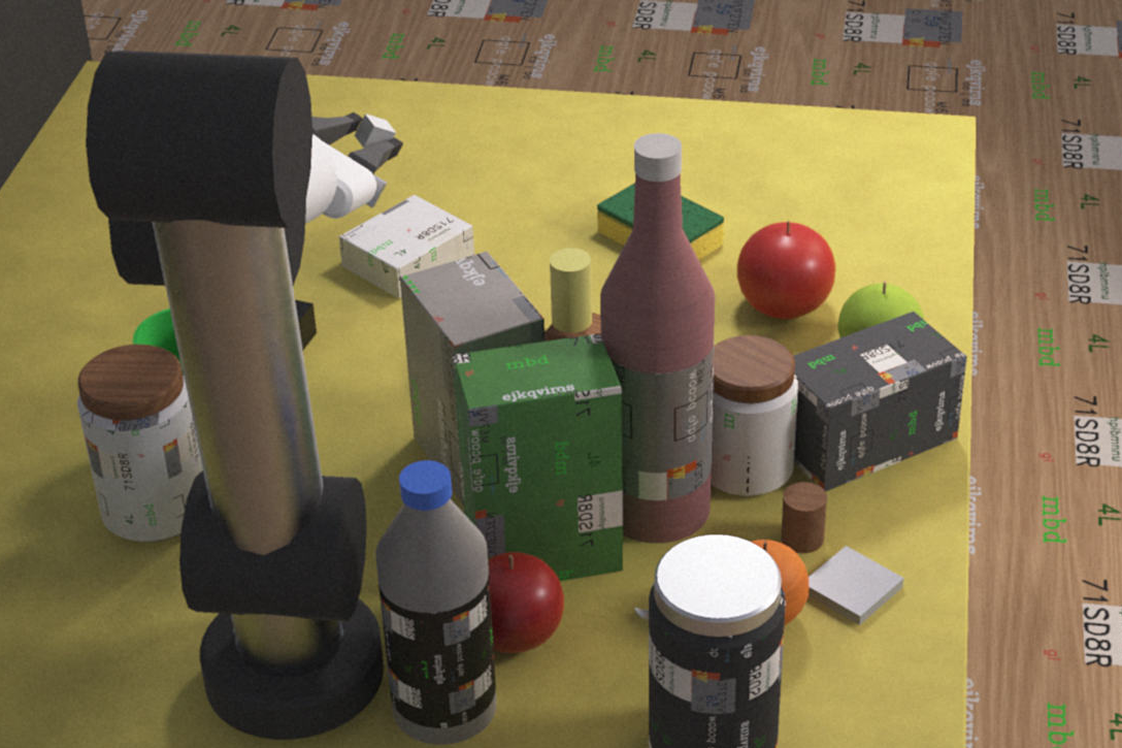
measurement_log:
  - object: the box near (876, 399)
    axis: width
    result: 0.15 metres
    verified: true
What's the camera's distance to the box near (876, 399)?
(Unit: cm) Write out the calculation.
Physical size ≈ 15.0 cm (given)
Edges: (795, 429), (966, 364)
Size in pixels = √((966 - 795)² + (429 - 364)²) = 183 px
Focal length ≈ 2130 px
Depth = focal length × physical size / size in pixels = 2130 × 15.0 / 183 = 174.6 cm
